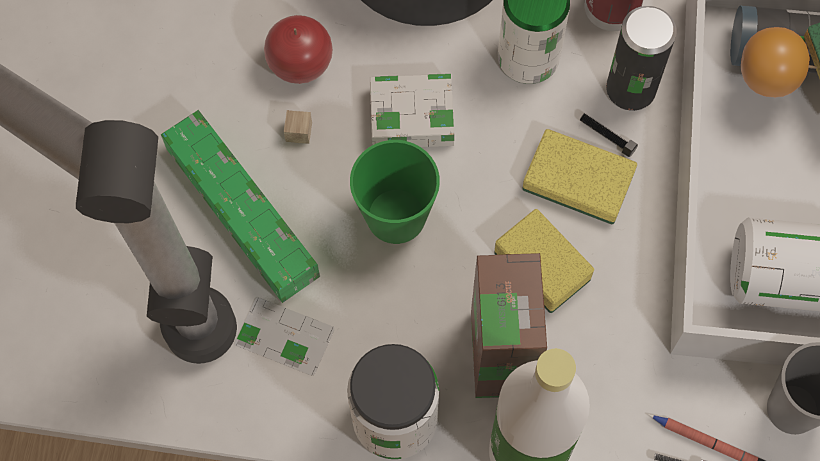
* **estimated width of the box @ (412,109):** 8.4 cm.
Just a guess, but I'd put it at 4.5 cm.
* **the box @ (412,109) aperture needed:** 8.4 cm.
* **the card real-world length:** 8.5 cm.
